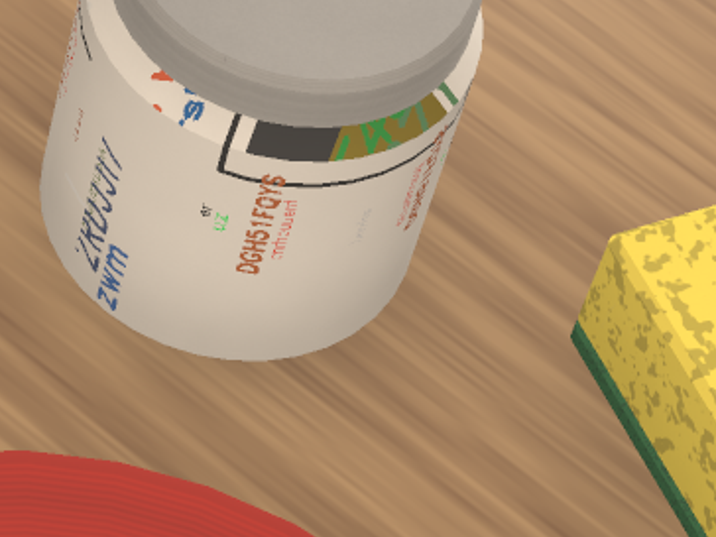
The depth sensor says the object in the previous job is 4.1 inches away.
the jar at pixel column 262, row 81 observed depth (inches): 31.9
